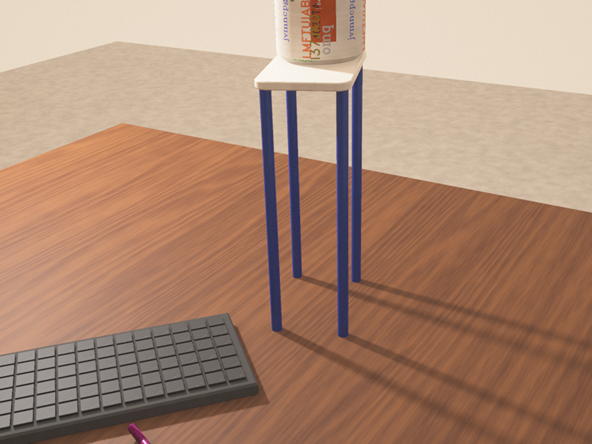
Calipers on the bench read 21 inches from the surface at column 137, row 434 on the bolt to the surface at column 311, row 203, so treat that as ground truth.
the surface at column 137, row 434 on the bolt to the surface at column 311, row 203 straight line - 21 inches.
